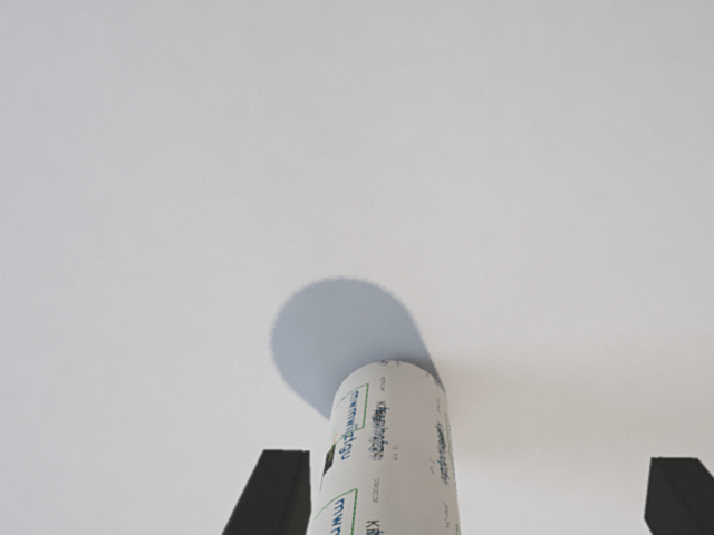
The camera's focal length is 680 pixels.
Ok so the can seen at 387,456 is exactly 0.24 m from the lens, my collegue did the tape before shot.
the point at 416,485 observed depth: 0.228 m.
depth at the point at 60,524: 0.358 m.
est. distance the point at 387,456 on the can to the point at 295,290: 0.093 m.
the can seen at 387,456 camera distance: 0.24 m.
